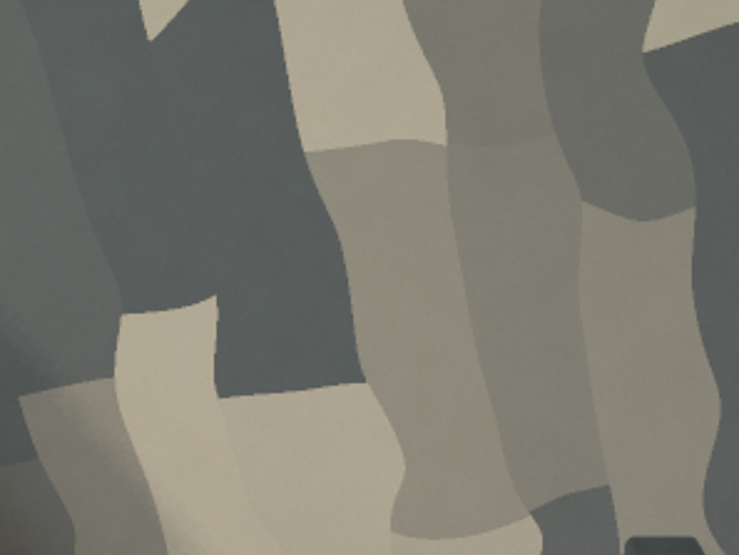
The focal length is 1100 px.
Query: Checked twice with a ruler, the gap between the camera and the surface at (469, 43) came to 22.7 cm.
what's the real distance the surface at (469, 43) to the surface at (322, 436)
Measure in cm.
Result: 9.3 cm
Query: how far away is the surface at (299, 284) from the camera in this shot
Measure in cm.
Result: 24 cm
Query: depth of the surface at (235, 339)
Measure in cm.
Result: 24.3 cm
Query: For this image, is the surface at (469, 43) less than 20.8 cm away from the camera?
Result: no
